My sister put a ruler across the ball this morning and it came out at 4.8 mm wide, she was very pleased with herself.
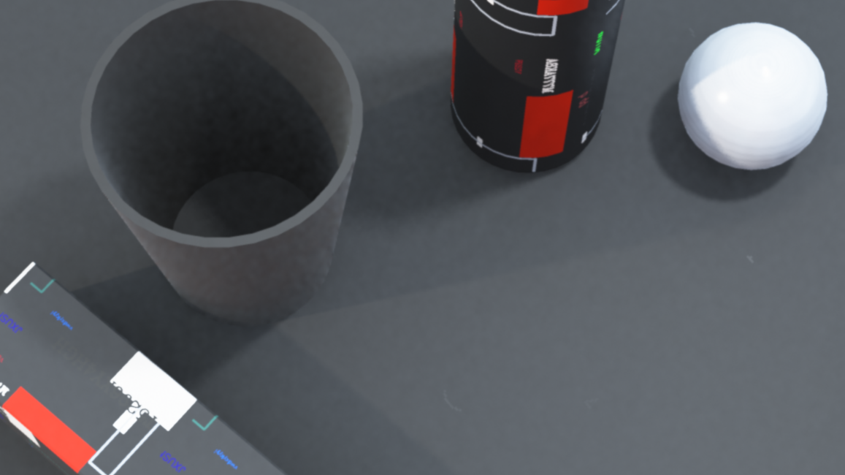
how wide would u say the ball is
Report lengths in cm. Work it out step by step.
4.8 mm can't be right, so I'll go by the picture.
Distance from the camera ≈ 67.2 cm
Endpoints: (683, 73), (821, 119)
Size in pixels = √((821 − 683)² + (119 − 73)²) = 145 px
Focal length ≈ 2020 px
Actual size = distance from the camera × size in pixels ÷ focal length = 67.2 × 145 ÷ 2020 = 4.8 cm
